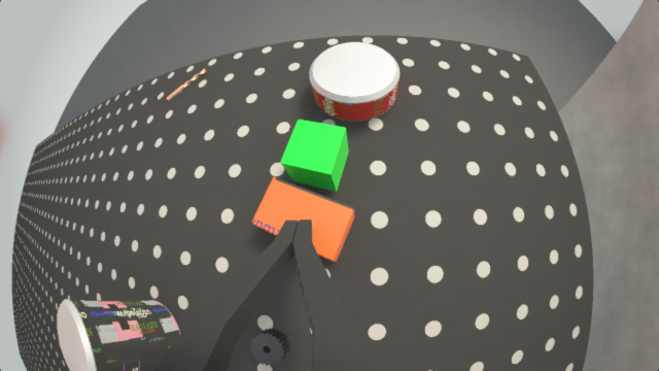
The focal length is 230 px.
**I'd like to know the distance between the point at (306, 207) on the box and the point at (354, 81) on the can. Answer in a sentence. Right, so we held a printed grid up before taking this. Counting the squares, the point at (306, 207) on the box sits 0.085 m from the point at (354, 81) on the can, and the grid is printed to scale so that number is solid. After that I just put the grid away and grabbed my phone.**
A string stretched from the point at (306, 207) on the box to the point at (354, 81) on the can would measure 0.085 m.

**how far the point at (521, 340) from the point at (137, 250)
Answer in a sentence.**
Taking depth into account, the point at (521, 340) and the point at (137, 250) are 0.301 m apart.

